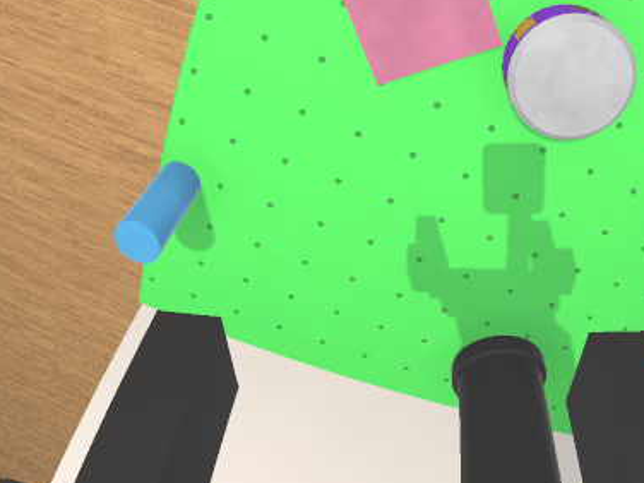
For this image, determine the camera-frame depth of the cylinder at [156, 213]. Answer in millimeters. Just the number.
378
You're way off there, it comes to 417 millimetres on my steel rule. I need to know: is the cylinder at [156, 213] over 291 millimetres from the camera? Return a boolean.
true
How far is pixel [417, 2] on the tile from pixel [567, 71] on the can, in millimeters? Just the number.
115
